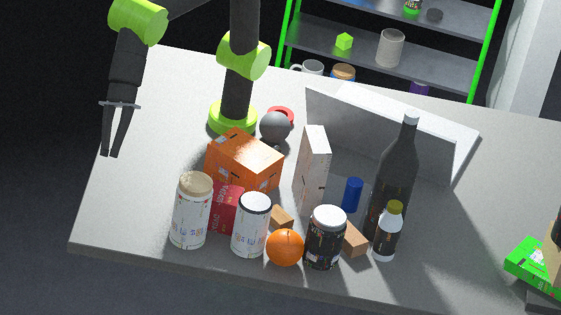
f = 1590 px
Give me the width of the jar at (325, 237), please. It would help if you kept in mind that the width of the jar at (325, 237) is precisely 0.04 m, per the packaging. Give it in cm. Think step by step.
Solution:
Physical size: about 4.0 cm (your figure)
There's nothing to calculate: the width is 4.0 cm.
